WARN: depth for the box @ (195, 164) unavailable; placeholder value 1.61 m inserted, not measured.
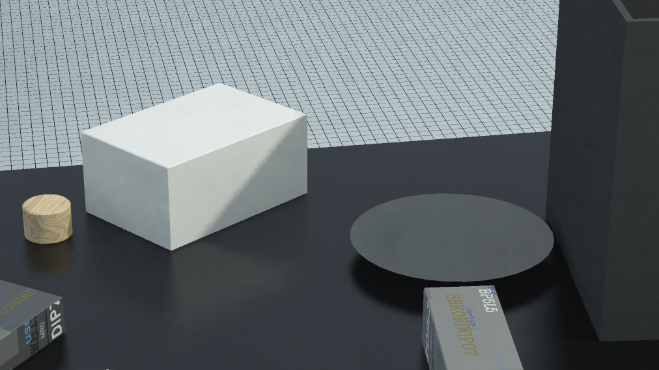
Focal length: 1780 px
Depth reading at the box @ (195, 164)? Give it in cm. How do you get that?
Actual size ~ 17.8 cm
Opposite edges: (85, 205), (307, 127)
Size in the image = sqrt((307 - 85)**2 + (205 - 127)**2) = 235 px
Distance = focal length * actual size / size in the image = 1780 * 17.8 / 235 = 134.8 cm
